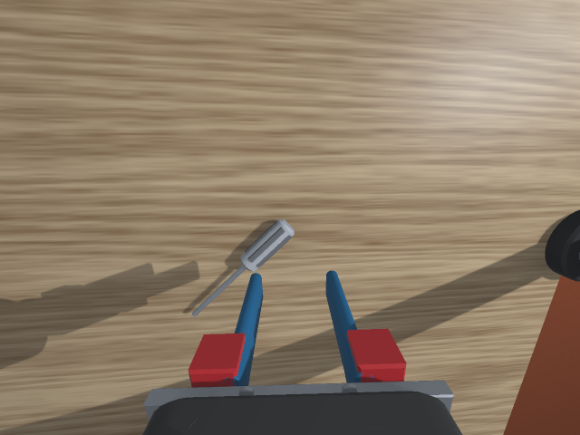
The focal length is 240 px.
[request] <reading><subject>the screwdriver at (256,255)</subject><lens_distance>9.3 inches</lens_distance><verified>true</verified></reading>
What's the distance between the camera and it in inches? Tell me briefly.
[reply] It's 9.3 inches away.
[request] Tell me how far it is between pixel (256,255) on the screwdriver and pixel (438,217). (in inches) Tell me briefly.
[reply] 8 inches
